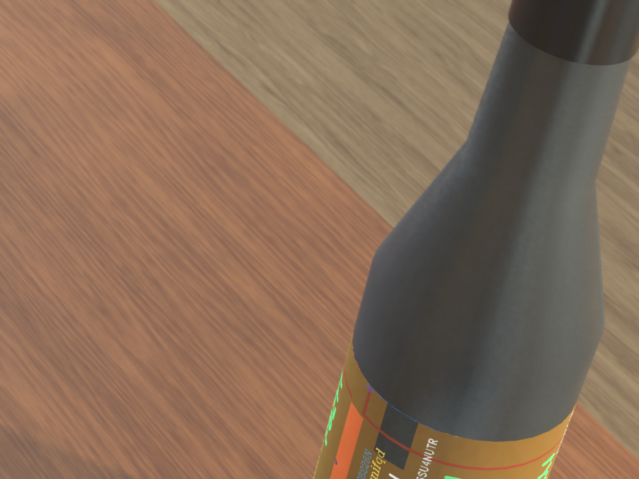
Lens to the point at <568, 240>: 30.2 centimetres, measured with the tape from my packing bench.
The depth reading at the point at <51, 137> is 52.3 centimetres.
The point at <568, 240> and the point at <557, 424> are 4.2 centimetres apart.
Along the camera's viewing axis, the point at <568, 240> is 30.2 centimetres out.
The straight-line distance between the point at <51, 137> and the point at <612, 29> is 27.8 centimetres.
